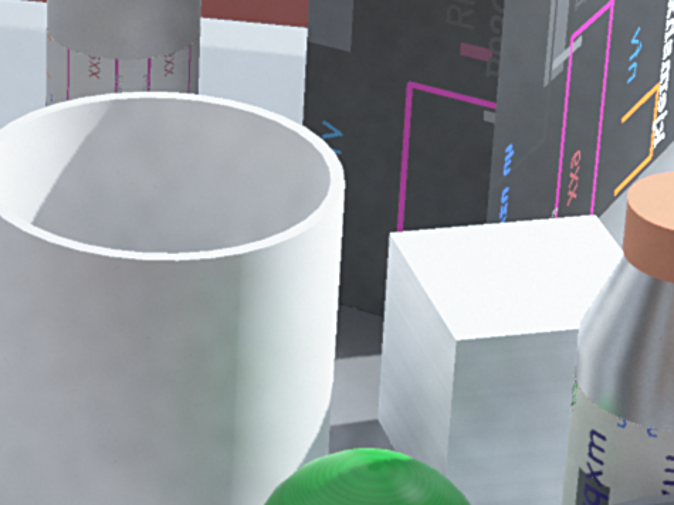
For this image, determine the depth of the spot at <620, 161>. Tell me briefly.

965mm.

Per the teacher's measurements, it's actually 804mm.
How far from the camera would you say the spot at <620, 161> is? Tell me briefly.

Depth: 804mm.

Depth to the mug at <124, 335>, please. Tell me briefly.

620mm.

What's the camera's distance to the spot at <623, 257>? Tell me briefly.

That's 611mm.

